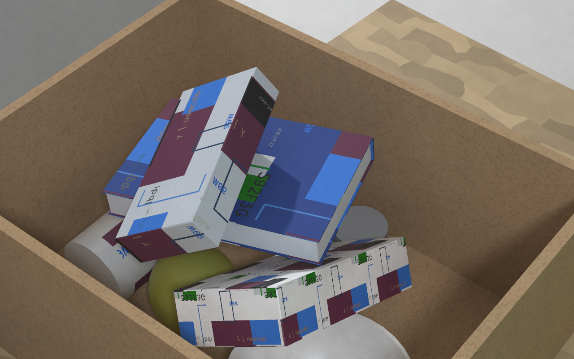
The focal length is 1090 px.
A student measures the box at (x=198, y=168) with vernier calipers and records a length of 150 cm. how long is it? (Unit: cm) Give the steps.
150 cm can't be right, so I'll go by the picture.
Depth ≈ 79.2 cm
Opposite edges: (159, 258), (246, 70)
Span in pixels = sqrt((246 - 159)^2 + (258 - 70)^2) = 207 px
Actual span = depth * span in pixels / focal length = 79.2 * 207 / 1090 = 15.0 cm
